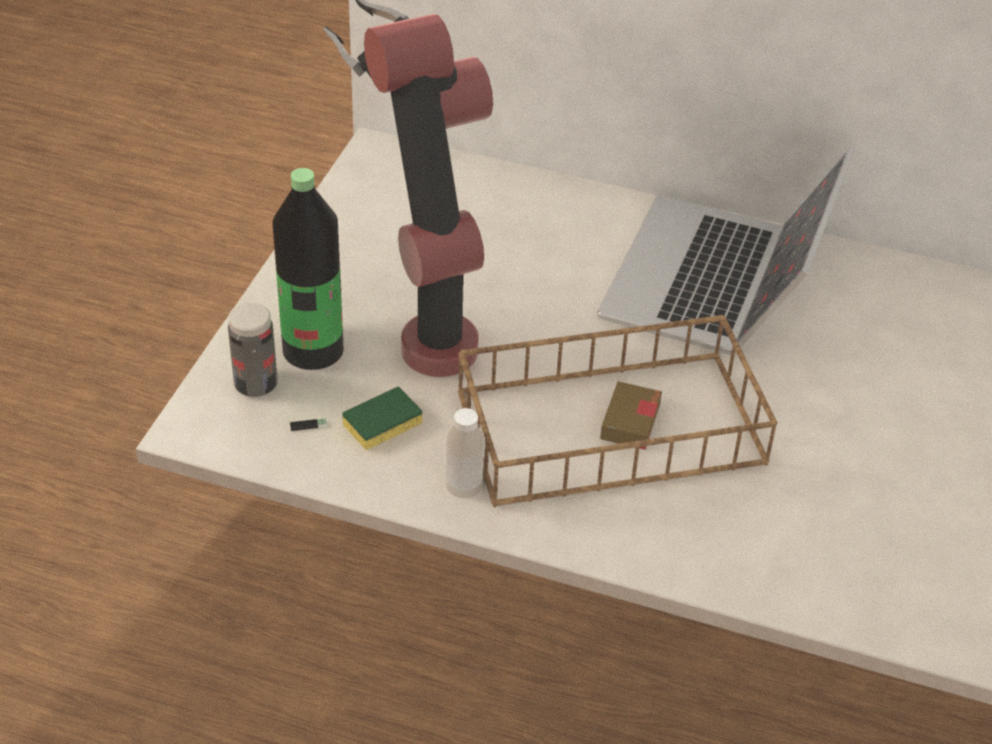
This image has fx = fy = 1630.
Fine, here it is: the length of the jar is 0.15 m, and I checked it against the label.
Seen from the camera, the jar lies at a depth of 2.45 m.
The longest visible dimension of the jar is 0.15 m.
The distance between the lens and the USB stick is 2.48 m.
